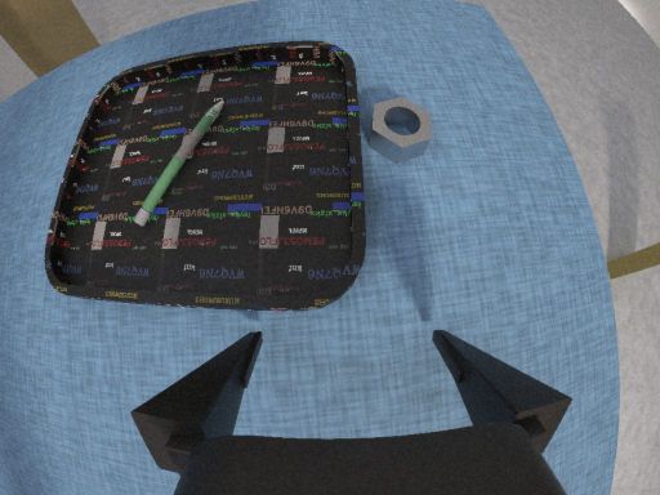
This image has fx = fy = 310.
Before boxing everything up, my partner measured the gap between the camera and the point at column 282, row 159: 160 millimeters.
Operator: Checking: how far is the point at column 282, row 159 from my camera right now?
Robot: 160 millimeters
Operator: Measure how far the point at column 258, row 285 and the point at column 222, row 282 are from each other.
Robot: 18 millimeters
